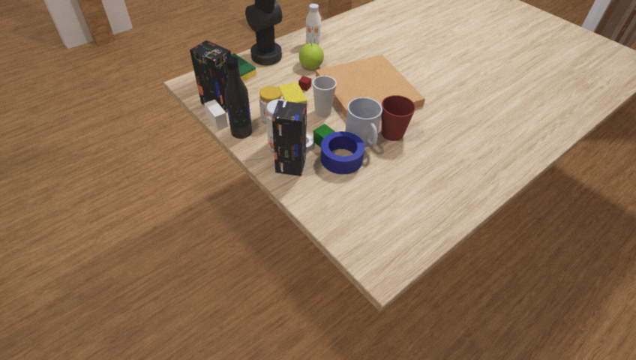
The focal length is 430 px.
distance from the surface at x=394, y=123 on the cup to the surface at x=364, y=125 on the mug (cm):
8.5
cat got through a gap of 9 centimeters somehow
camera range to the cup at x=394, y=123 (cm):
114.4
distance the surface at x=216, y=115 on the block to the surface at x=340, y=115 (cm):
36
